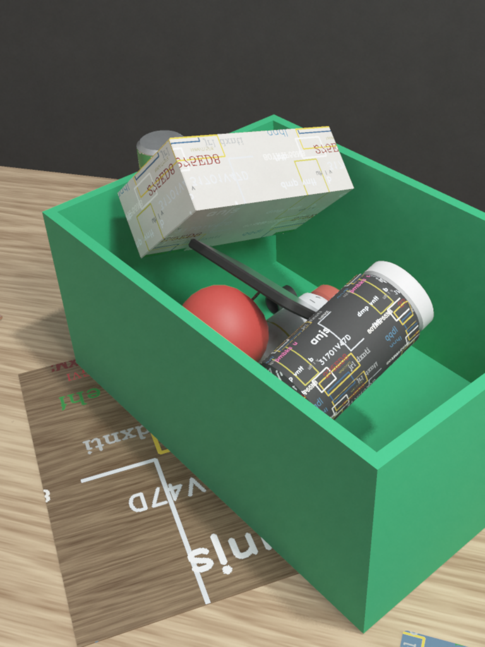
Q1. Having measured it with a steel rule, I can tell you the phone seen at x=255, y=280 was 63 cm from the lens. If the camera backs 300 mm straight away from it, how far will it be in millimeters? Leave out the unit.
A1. 930

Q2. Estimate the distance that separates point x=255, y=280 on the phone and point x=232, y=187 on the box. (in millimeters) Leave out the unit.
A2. 83

